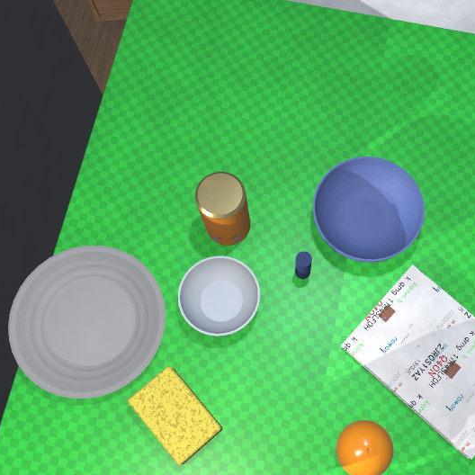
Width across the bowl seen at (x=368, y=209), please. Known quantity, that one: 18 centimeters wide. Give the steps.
Real span = 18.0 cm, as given
No estimate is needed, so the answer is 18.0 cm.
